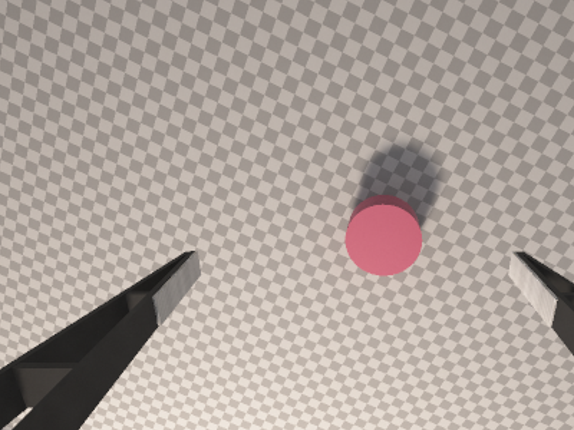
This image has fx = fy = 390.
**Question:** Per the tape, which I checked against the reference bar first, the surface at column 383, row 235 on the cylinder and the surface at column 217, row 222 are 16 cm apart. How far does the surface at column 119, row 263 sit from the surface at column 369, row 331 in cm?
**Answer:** 26 cm

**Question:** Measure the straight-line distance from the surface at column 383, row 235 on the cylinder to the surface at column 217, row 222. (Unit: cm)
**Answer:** 16 cm

